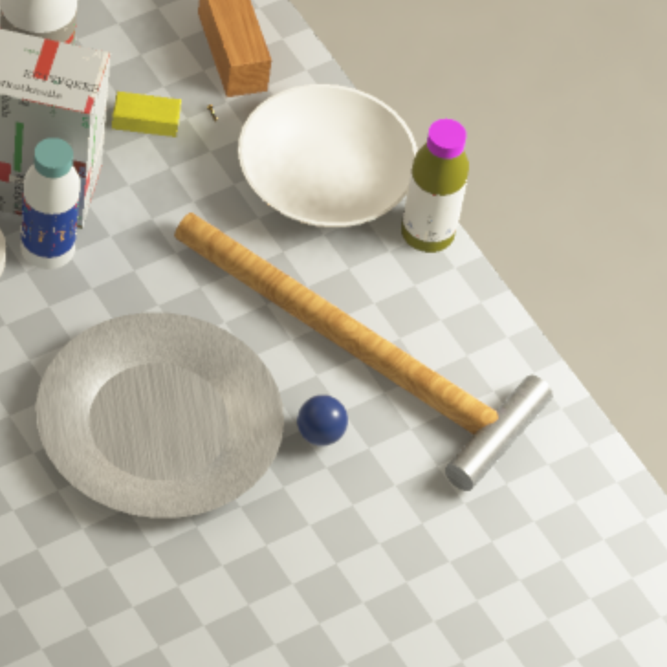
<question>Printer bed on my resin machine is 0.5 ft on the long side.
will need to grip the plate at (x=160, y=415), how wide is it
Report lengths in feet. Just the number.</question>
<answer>0.6</answer>
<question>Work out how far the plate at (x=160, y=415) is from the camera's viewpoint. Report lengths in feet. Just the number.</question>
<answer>9.1</answer>
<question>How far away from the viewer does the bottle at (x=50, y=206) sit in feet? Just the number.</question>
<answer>9.2</answer>
